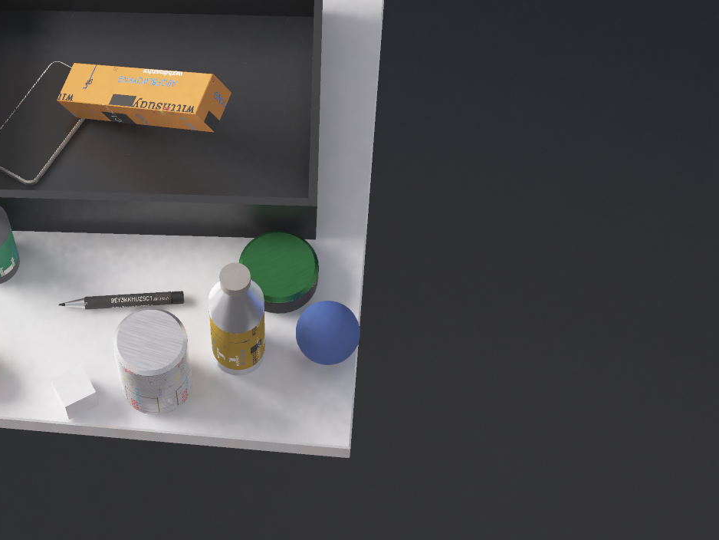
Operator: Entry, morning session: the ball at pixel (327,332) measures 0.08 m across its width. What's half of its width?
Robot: 0.04 m
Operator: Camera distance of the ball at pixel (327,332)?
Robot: 2.15 m
